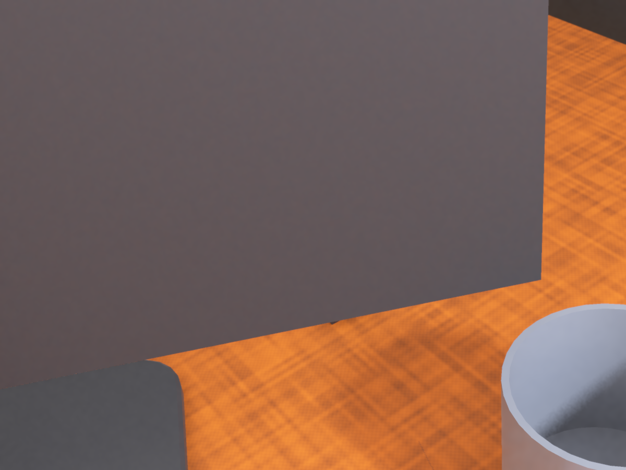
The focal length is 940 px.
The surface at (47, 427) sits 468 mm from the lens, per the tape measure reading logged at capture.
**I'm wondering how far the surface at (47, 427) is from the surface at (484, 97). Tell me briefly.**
Straight line: 277 mm.

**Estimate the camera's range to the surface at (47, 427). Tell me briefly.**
468 mm, as you mentioned.

